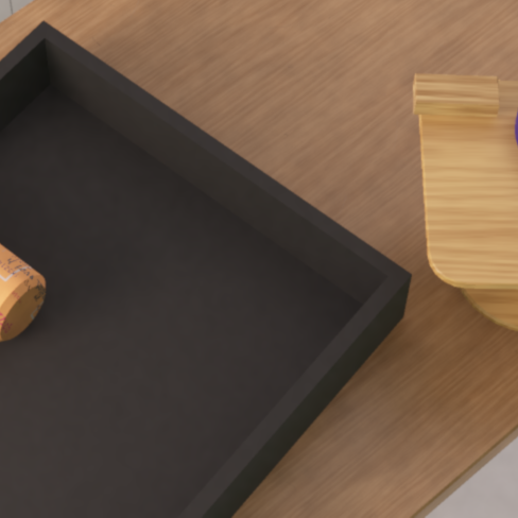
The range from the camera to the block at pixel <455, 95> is 4.8 ft.
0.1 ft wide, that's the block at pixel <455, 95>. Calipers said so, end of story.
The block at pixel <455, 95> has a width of 0.1 ft.
